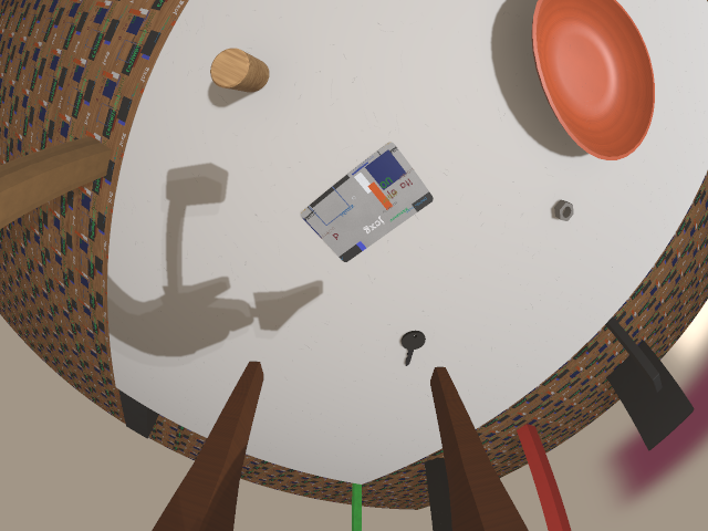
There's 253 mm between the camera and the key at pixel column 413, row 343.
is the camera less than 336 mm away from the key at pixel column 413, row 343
Yes
